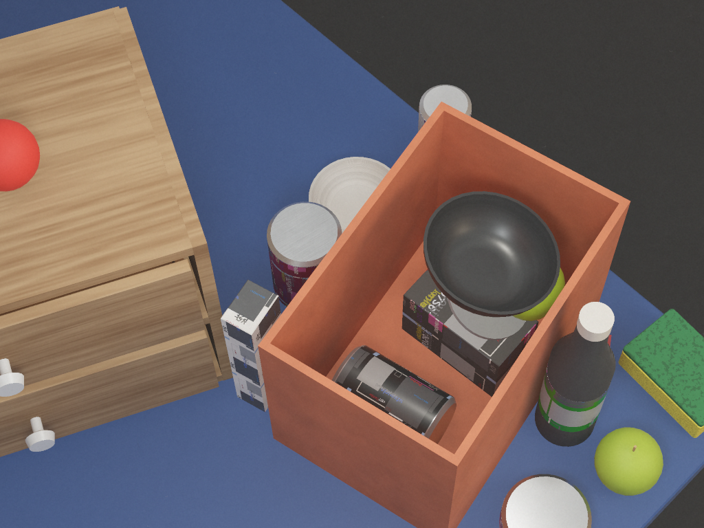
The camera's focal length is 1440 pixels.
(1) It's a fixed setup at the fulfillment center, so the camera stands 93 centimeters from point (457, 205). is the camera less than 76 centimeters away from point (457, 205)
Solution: No.
